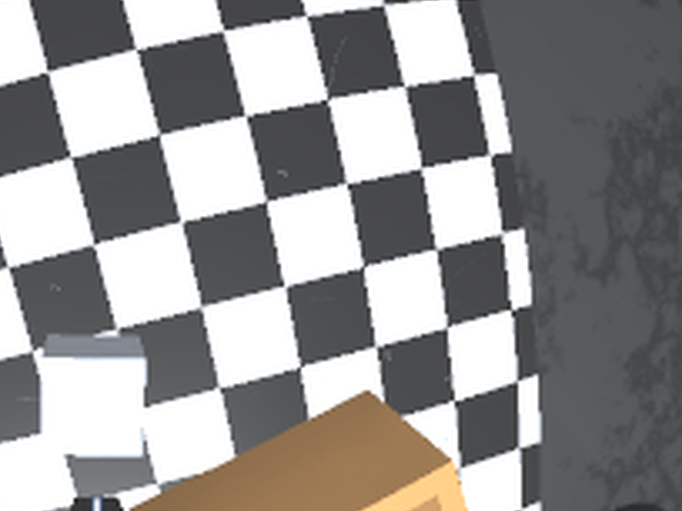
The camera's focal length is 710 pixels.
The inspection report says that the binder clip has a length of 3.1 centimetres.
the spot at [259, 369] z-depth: 23 centimetres
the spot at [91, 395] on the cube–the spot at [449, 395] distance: 13.2 centimetres
